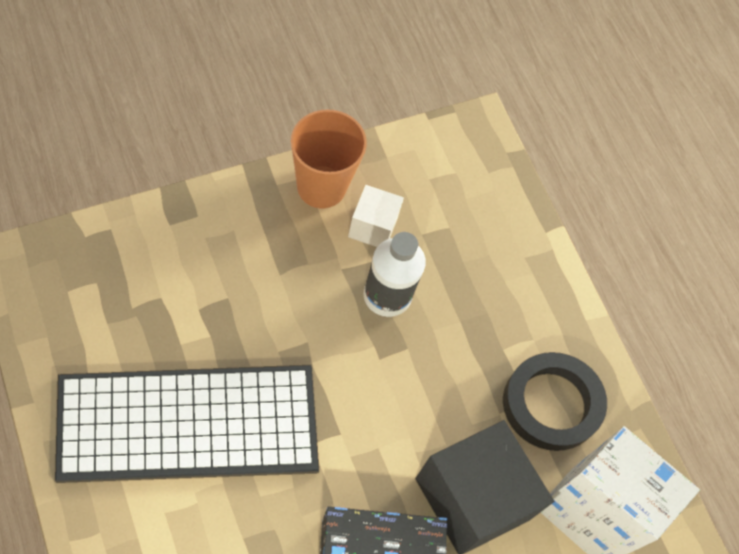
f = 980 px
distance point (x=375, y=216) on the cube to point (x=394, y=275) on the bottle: 0.115 meters
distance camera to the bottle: 1.099 meters
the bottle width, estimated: 0.056 meters
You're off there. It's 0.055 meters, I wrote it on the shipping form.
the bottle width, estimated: 0.055 meters
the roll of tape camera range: 1.116 meters
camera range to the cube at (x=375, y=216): 1.157 meters
